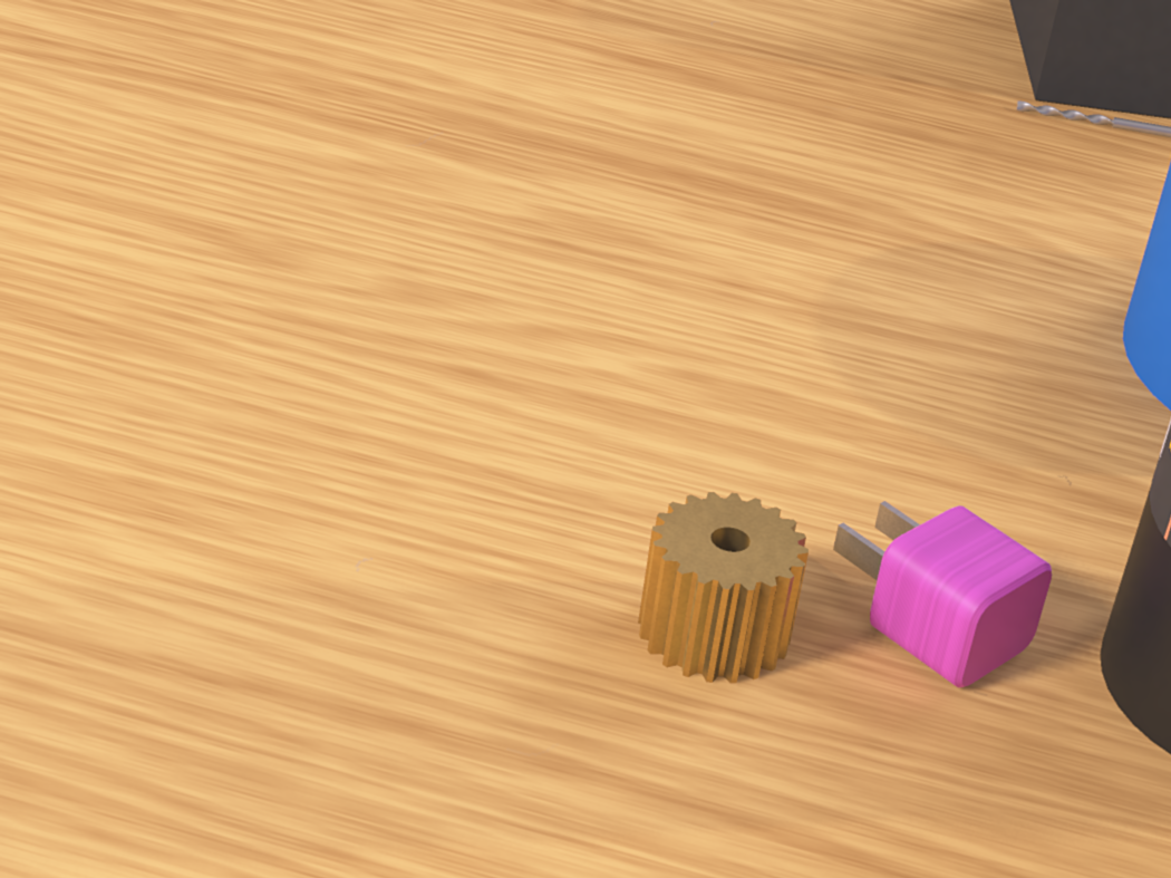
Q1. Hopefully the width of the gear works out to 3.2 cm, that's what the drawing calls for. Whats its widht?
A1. 2.9 cm

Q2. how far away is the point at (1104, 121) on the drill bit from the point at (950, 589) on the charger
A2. 26.7 cm

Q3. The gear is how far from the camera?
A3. 38.9 cm

